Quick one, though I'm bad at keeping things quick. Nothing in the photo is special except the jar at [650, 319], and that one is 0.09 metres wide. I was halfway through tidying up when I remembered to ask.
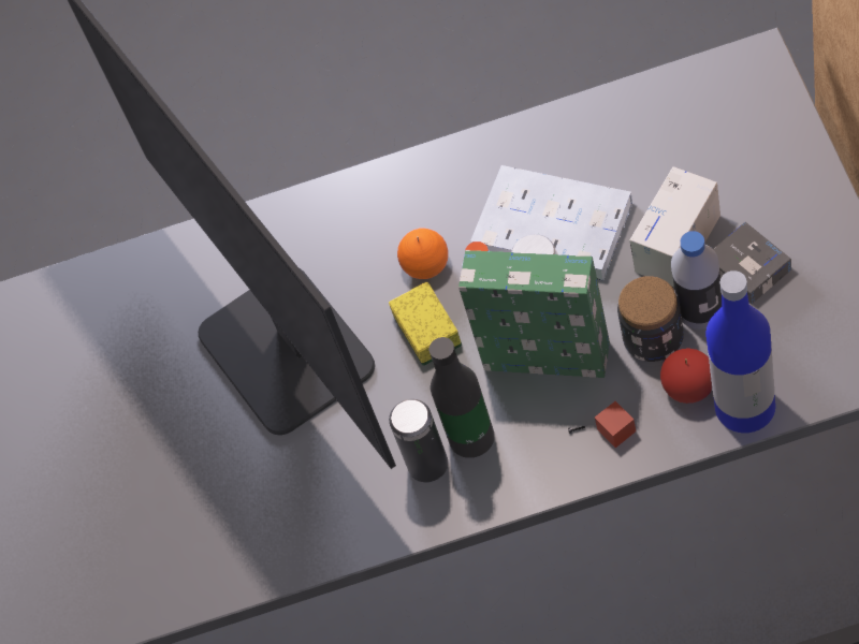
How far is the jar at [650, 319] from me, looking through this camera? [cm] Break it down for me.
Actual span ≈ 9.0 cm (as stated)
Opposite edges: (619, 324), (680, 314)
Span in the image = √((680 − 619)² + (324 − 314)²) = 62 px
Focal length ≈ 2100 px
Depth = focal length × actual span / span in the image = 2100 × 9.0 / 62 = 304.8 cm
